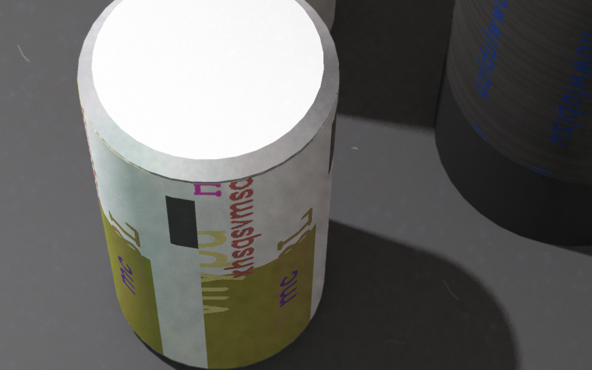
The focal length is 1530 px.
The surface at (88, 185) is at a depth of 51 cm.
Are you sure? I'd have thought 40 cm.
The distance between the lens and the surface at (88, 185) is 51 cm.
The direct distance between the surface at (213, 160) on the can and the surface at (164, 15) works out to 5 cm.
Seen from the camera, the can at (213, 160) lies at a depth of 37 cm.
